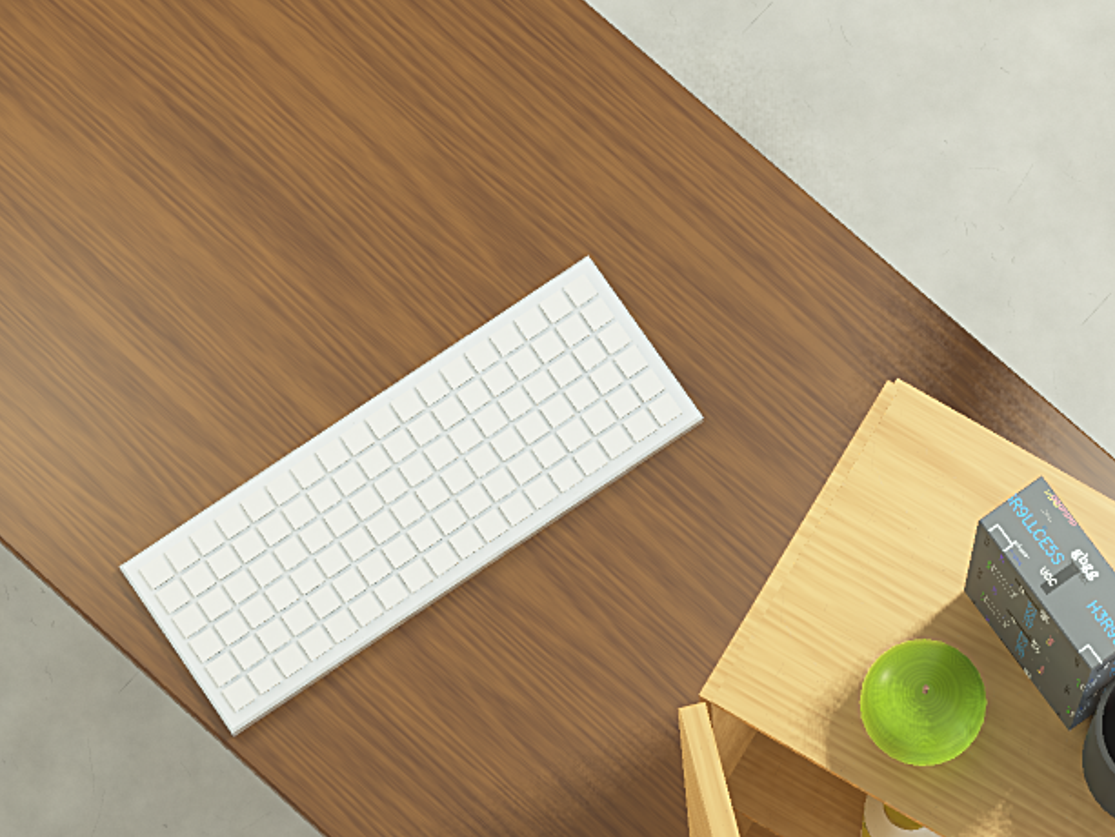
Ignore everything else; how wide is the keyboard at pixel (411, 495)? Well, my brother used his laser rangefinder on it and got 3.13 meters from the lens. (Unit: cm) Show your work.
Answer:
Depth ≈ 313.0 cm, as given
Edge pixels: (356, 410), (468, 578)
Size in pixels = √((468 − 356)² + (578 − 410)²) = 202 px
Focal length ≈ 4610 px
True size = depth × size in pixels ÷ focal length = 313.0 × 202 ÷ 4610 = 13.7 cm
